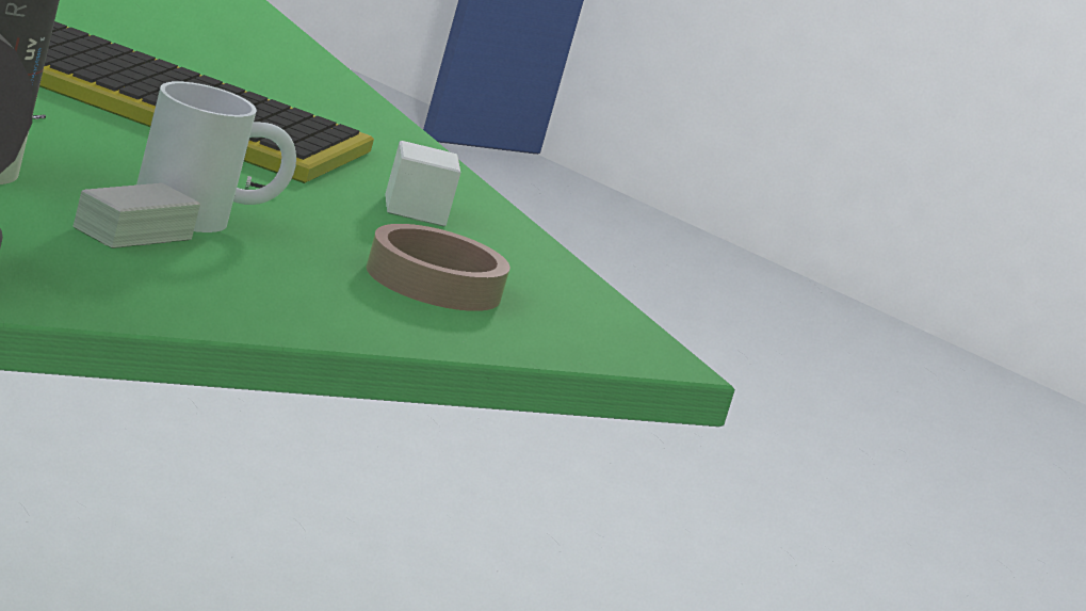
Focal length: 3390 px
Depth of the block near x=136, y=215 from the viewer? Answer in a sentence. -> That's 2.17 m.
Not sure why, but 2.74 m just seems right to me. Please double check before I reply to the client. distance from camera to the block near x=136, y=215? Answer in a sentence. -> The block near x=136, y=215 sits about 2.17 m away.
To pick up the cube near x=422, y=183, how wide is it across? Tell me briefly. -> About 0.05 m.
